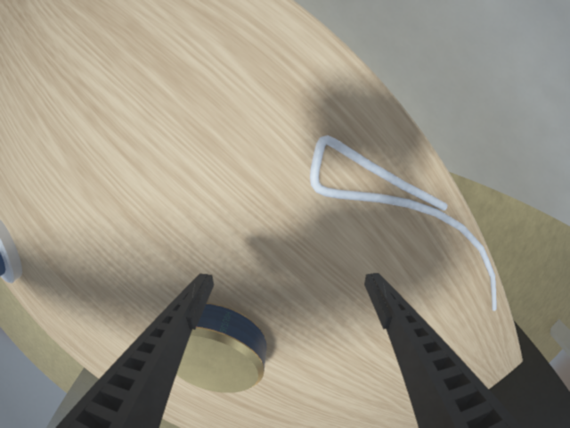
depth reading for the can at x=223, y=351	0.147 m.
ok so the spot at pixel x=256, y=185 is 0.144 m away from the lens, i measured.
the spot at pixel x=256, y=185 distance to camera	0.144 m.
